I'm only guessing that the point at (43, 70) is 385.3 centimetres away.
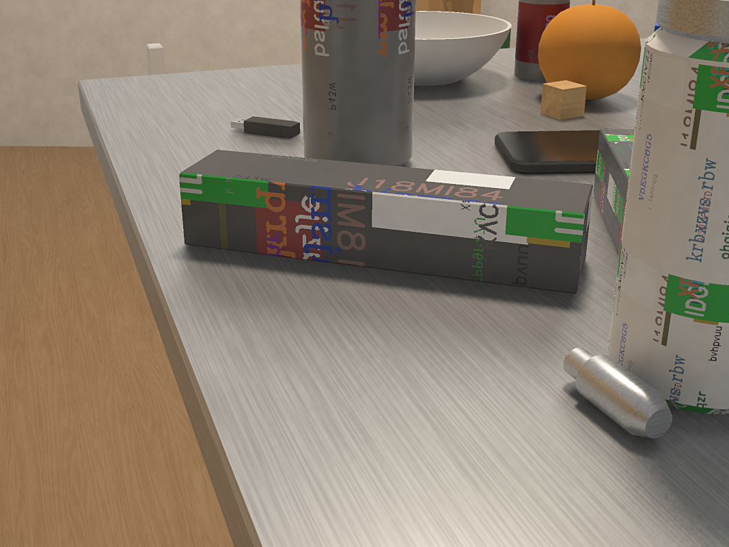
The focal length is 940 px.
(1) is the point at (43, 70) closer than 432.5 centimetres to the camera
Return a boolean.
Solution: True
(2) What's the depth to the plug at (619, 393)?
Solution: 33.2 centimetres
